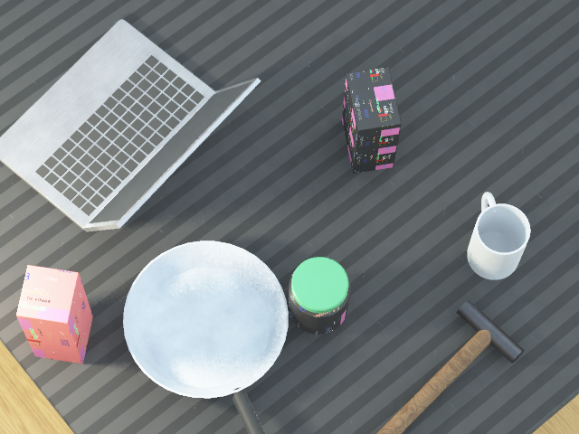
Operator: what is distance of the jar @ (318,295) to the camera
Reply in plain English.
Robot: Depth: 2.3 metres.
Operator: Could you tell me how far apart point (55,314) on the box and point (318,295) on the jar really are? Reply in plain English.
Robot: Just about 0.37 metres.
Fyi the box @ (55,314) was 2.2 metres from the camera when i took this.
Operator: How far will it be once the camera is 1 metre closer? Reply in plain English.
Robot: That comes to 1.2 metres.
